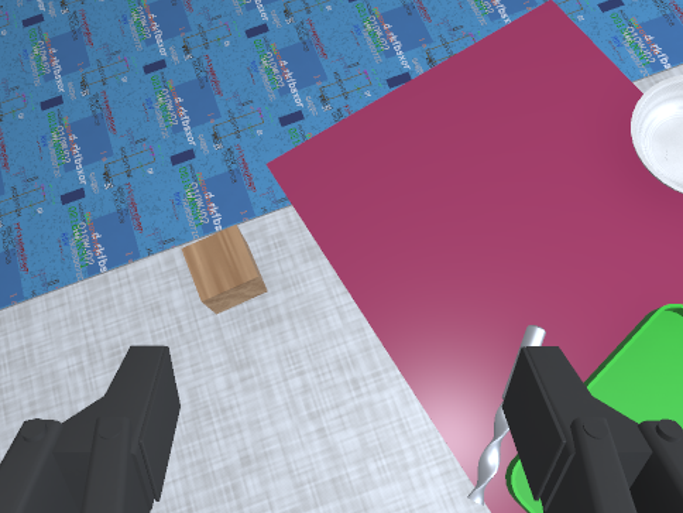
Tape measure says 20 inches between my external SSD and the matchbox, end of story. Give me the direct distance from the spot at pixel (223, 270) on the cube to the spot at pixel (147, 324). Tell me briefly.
About 3.1 inches apart.
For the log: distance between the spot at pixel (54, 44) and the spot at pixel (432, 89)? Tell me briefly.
It comes to 55.4 inches.
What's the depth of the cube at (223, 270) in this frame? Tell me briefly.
The camera is 13.9 inches from the cube at (223, 270).
